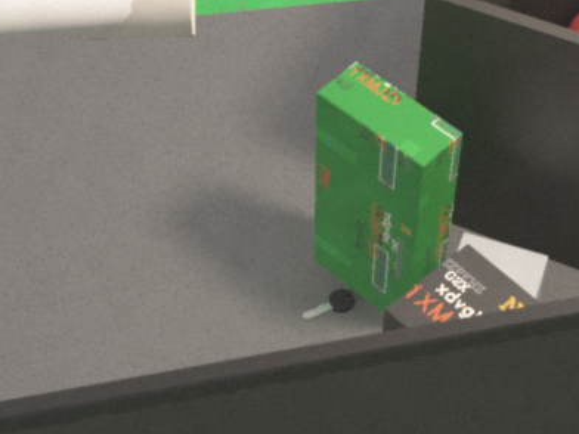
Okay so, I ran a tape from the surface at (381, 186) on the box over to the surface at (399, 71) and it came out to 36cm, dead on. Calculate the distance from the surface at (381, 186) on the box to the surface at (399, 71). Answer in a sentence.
In the real scene, the surface at (381, 186) on the box and the surface at (399, 71) are separated by 36cm, point to point.
